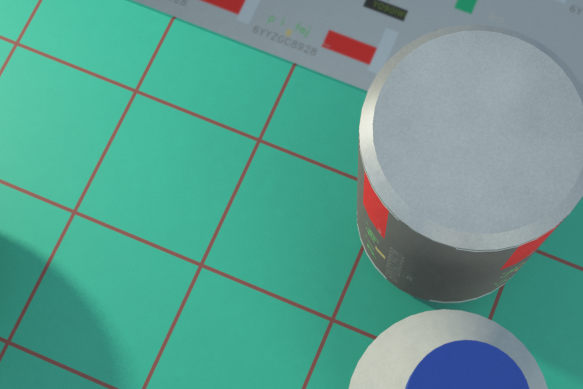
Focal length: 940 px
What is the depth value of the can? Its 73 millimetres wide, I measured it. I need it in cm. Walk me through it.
Real size = 7.3 cm (from the question)
Edges: (374, 78), (548, 237)
Size in pixels = √((548 − 374)² + (237 − 78)²) = 236 px
Depth = focal length × real size / size in pixels = 940 × 7.3 / 236 = 29.1 cm
